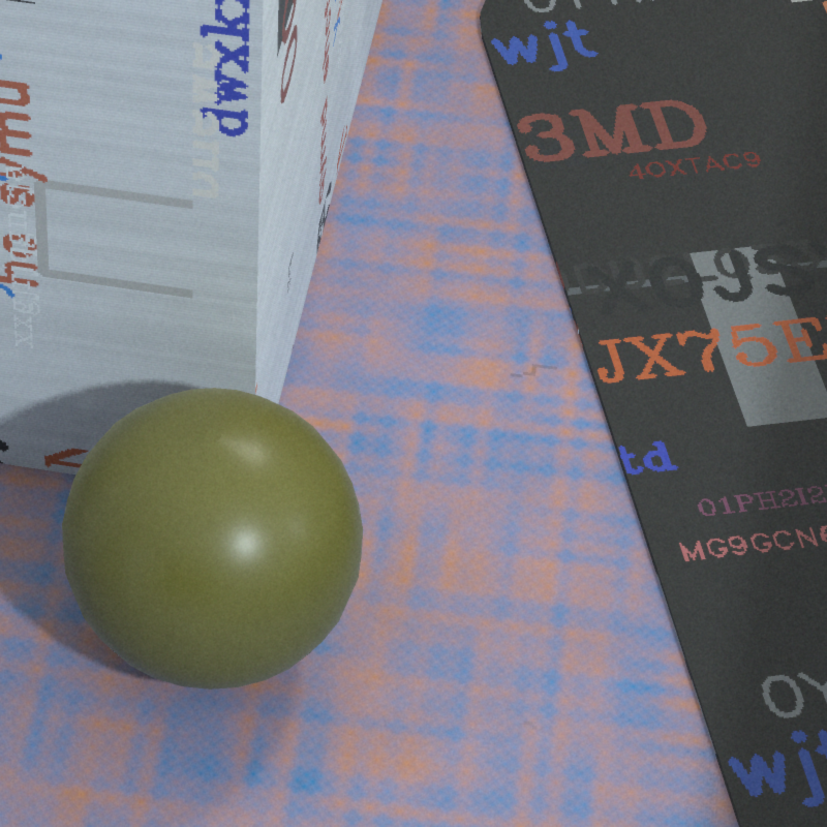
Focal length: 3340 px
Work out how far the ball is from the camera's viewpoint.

45.4 cm

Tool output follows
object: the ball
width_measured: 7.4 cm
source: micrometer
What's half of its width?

3.7 cm

